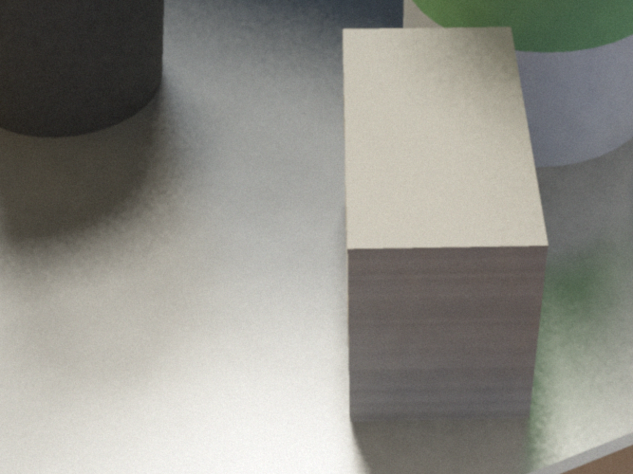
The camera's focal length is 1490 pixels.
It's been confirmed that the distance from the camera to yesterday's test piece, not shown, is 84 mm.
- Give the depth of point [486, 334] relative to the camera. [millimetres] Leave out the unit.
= 338
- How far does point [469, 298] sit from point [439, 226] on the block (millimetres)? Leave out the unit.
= 18
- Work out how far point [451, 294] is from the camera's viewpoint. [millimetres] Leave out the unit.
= 330
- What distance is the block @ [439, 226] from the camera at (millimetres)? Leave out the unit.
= 325
